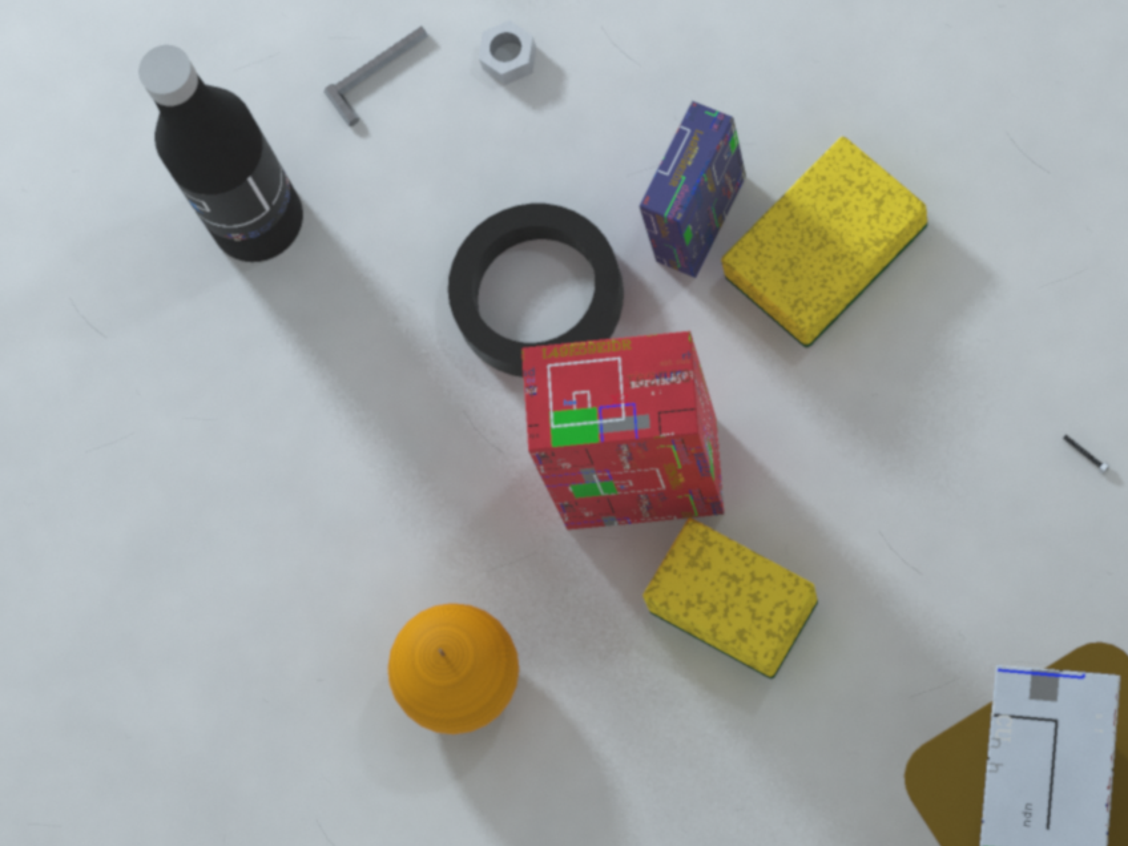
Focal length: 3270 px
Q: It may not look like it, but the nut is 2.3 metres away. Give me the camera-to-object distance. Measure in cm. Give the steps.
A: Depth ≈ 230.0 cm, as given
Answer: 230.0 cm
